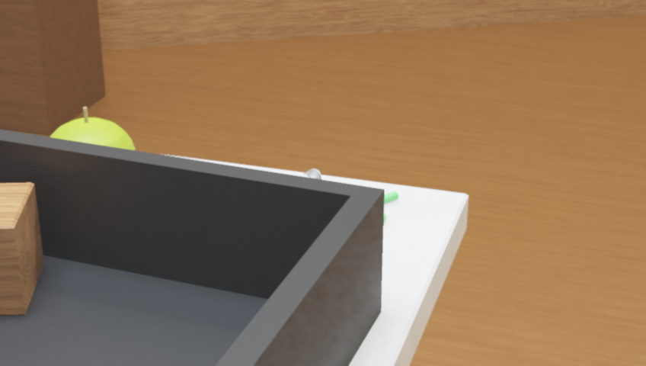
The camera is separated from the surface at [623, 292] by 2407 mm.
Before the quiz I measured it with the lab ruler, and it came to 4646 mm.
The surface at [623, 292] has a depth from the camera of 4646 mm.
